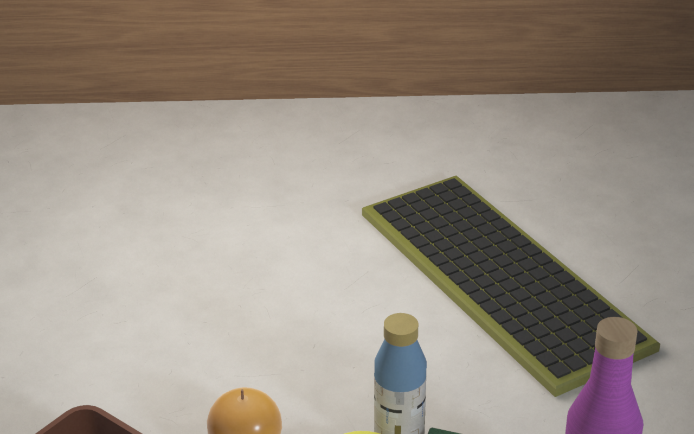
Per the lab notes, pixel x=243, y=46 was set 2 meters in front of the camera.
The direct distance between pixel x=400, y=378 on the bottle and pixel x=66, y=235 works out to 0.6 meters.
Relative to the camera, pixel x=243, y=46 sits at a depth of 2 meters.
